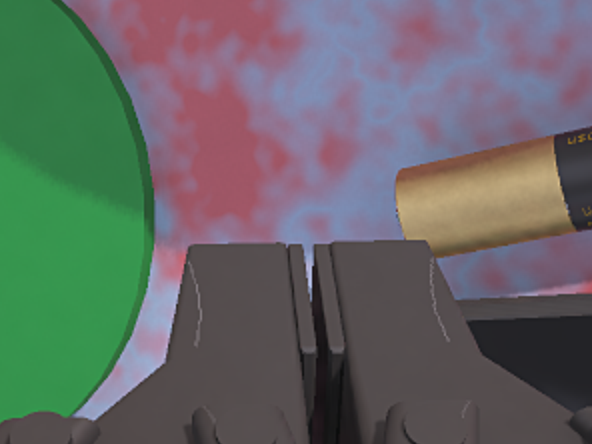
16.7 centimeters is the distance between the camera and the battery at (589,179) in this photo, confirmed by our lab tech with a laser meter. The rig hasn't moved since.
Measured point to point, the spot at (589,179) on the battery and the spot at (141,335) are 8.3 centimeters apart.
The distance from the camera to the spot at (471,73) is 18.4 centimeters.
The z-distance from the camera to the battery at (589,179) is 16.7 centimeters.
